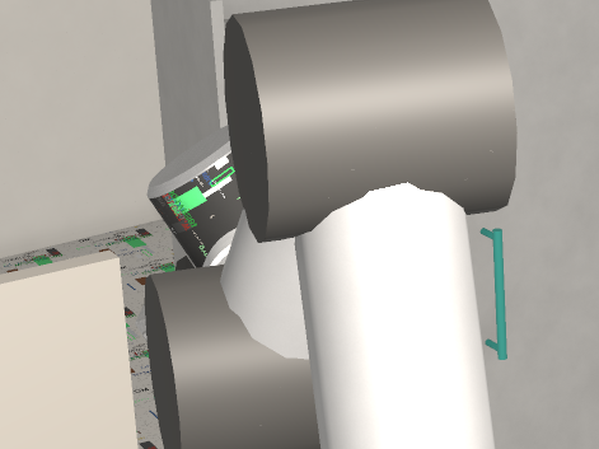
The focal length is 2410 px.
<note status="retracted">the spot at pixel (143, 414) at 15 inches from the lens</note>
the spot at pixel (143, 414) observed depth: 132 inches
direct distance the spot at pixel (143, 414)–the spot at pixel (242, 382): 93 inches
